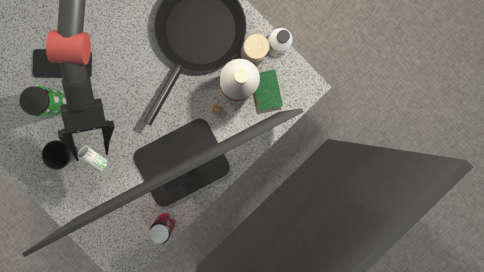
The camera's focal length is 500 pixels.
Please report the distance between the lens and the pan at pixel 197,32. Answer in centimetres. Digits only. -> 132.5
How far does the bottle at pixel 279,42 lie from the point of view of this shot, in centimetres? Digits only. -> 117.5
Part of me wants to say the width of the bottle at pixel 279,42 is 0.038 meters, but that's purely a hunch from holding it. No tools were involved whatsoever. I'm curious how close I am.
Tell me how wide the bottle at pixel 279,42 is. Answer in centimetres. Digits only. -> 5.3
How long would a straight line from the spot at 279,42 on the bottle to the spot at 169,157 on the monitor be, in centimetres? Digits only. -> 42.1
